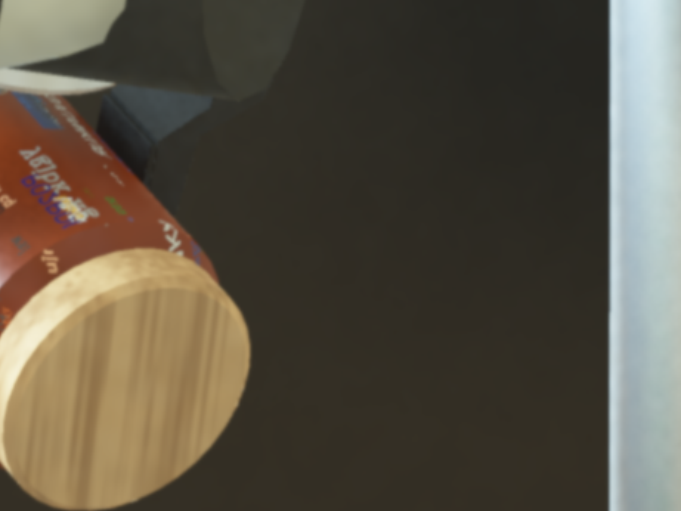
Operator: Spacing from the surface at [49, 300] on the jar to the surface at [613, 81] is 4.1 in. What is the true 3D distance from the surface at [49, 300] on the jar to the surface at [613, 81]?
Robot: 4.1 in.
